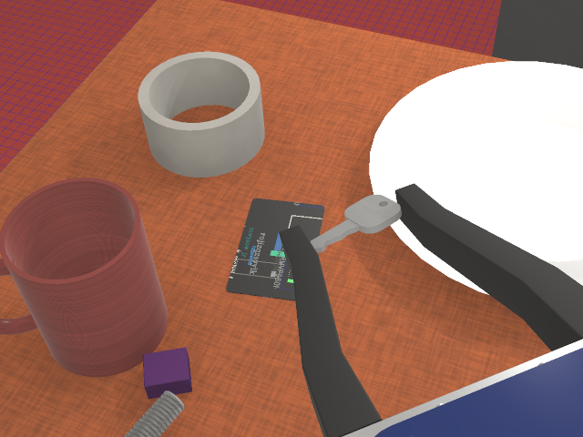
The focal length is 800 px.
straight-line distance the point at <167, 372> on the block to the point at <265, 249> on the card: 11.9cm
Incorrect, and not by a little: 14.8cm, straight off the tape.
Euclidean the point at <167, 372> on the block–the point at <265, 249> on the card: 14.8cm
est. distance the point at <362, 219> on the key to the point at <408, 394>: 22.2cm
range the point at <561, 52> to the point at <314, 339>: 198.2cm
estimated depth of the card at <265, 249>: 69cm
